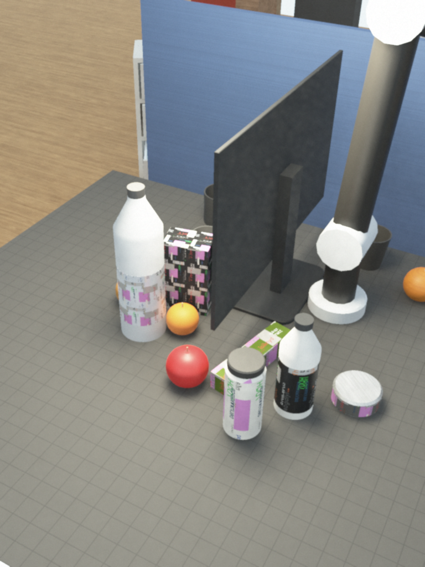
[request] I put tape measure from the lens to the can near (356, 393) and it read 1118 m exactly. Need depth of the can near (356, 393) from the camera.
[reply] It looks closer to 1118 mm, so I'd double-check that 1118 m.
